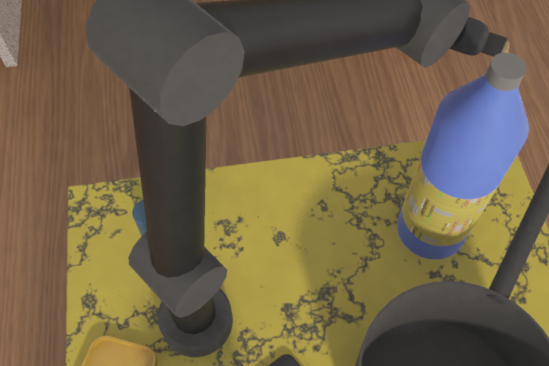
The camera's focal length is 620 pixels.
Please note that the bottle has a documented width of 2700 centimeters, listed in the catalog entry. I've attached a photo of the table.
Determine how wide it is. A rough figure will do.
It looks closer to 9 centimeters, so I'd double-check that 2700 centimeters.

